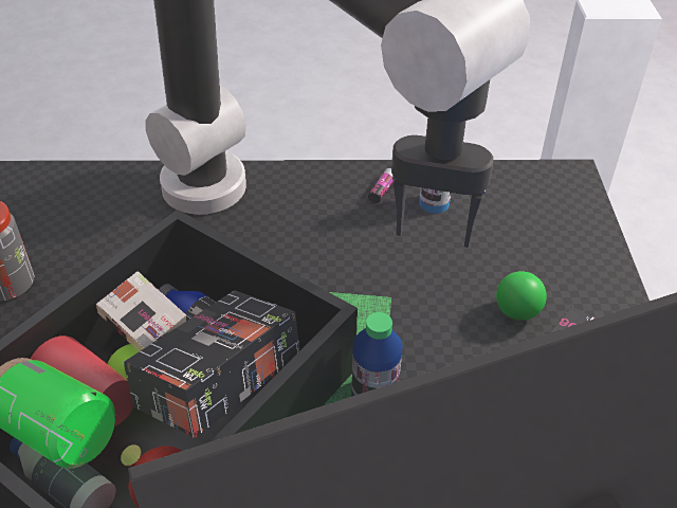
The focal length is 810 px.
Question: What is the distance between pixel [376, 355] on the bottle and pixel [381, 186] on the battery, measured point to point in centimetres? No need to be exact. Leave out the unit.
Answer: 42

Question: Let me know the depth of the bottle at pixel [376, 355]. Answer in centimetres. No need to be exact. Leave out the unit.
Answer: 93

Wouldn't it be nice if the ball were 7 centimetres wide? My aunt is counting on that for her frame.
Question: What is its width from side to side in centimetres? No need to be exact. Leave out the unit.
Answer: 6

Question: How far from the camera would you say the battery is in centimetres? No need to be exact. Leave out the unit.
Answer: 129

